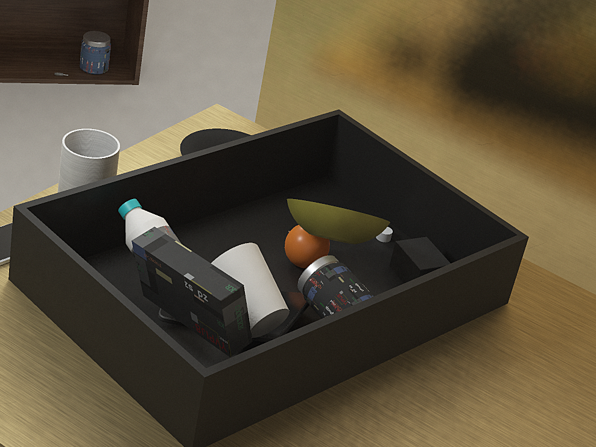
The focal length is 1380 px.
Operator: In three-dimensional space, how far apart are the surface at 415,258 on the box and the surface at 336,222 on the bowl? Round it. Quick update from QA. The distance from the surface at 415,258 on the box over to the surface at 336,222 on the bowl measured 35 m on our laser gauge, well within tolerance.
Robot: About 0.2 m, going by the photo. Is 35 m a typo?
